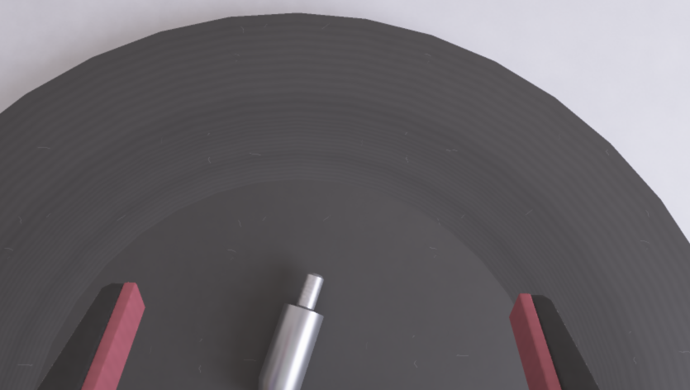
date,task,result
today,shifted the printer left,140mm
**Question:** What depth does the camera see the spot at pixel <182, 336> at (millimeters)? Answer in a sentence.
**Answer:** The range from the camera to the spot at pixel <182, 336> is 154mm.

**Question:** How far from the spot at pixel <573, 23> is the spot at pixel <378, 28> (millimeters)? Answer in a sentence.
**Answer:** A straight line from the spot at pixel <378, 28> to the spot at pixel <573, 23> would be 79mm long.

